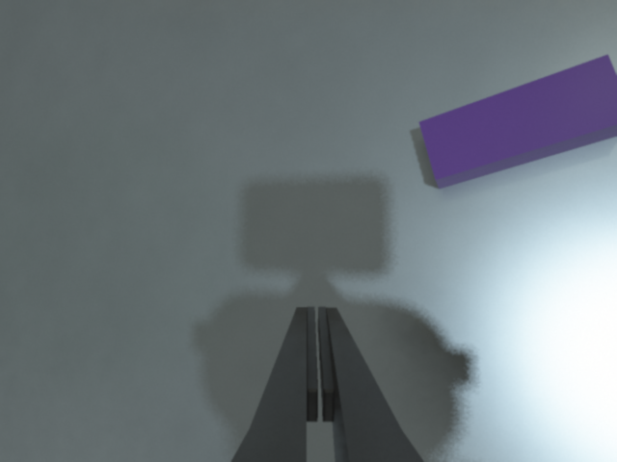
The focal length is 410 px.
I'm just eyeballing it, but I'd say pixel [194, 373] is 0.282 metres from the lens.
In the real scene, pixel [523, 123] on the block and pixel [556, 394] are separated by 0.104 metres, point to point.
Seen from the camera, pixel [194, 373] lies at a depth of 0.219 metres.
